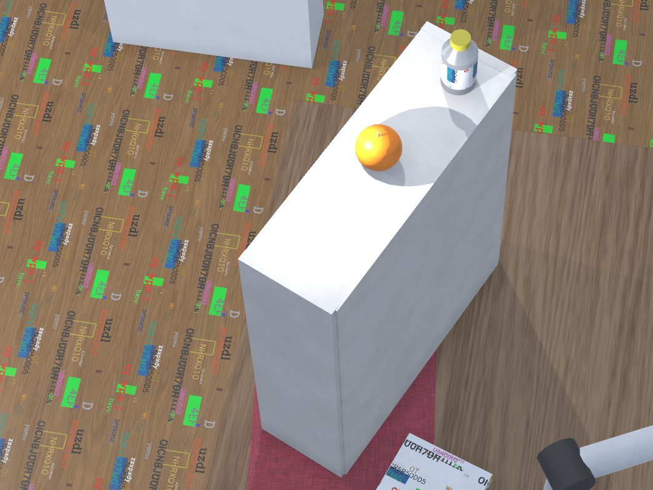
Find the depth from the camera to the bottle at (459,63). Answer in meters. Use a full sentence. Relative to the camera, the bottle at (459,63) sits at a depth of 2.87 metres.
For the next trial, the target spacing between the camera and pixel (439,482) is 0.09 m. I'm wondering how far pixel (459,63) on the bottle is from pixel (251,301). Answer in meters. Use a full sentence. The direct distance between pixel (459,63) on the bottle and pixel (251,301) works out to 0.47 metres.
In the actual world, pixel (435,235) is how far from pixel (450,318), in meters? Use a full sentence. A string stretched from pixel (435,235) to pixel (450,318) would measure 0.38 metres.
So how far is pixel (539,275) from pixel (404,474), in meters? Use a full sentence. The 3D distance between pixel (539,275) and pixel (404,474) comes to 0.46 metres.
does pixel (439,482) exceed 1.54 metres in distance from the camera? yes
